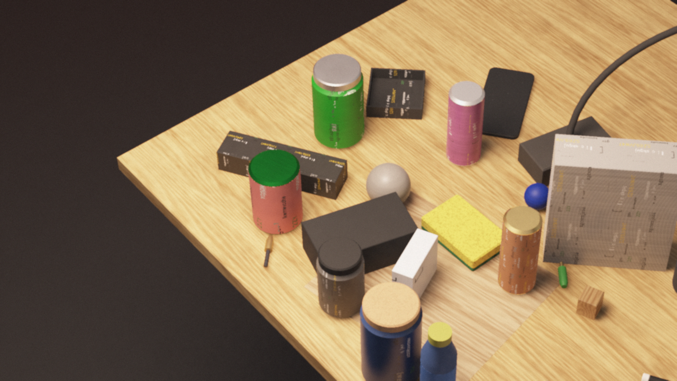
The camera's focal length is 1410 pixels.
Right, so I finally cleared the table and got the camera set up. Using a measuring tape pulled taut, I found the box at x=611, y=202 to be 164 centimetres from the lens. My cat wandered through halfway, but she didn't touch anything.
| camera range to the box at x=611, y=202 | 164 centimetres |
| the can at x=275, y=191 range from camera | 171 centimetres |
